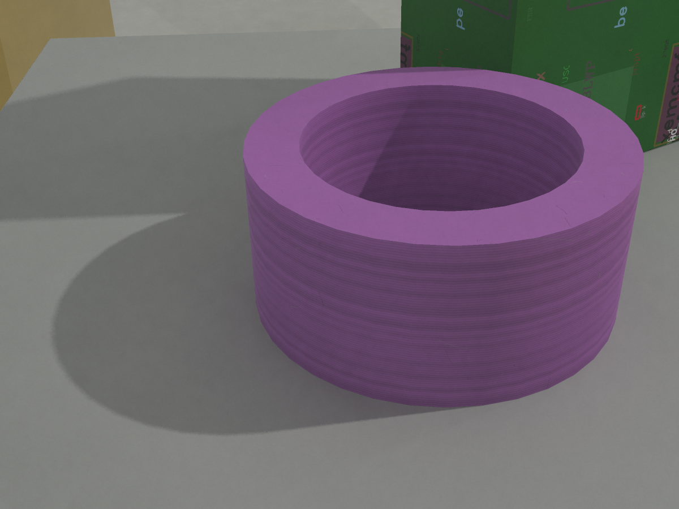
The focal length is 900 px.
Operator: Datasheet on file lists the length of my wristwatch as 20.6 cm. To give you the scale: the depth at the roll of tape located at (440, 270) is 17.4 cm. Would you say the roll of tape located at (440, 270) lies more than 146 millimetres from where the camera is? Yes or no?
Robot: Yes
